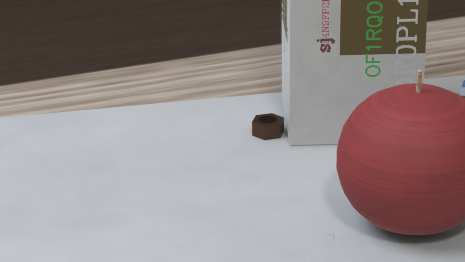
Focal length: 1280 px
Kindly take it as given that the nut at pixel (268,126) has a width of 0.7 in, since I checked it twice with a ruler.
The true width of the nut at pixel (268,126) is 0.7 in.
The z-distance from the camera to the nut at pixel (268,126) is 28.2 in.
